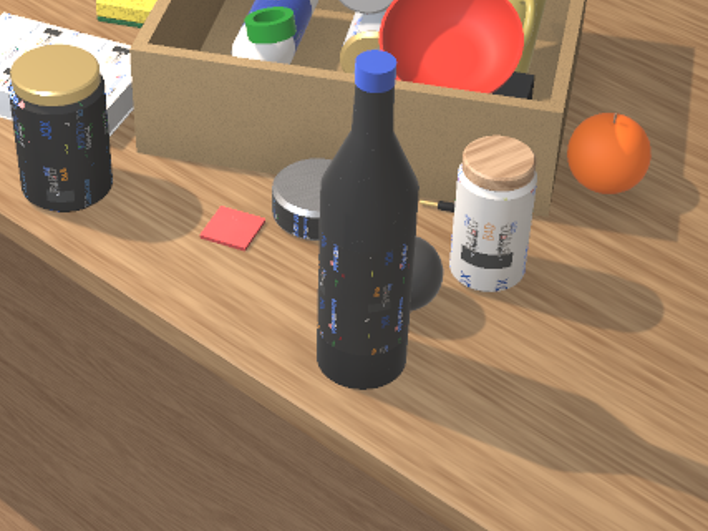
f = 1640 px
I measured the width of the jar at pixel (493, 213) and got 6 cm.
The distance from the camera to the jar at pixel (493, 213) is 125 cm.
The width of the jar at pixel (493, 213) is 6 cm.
